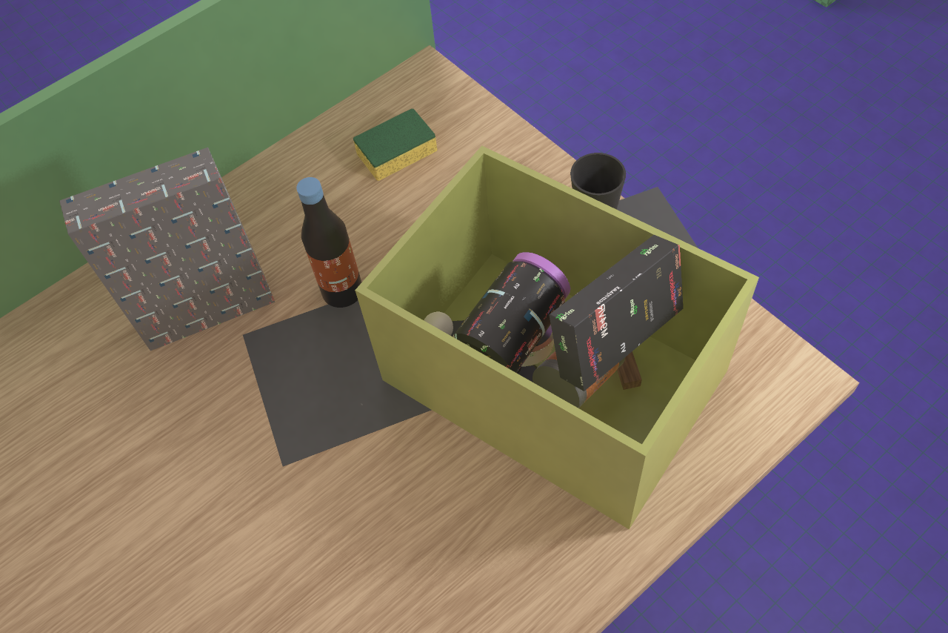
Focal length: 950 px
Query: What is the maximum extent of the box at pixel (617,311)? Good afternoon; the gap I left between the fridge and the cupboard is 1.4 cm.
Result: Approximately 18.8 cm.
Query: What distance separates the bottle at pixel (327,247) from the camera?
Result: 122.8 cm, roughly.
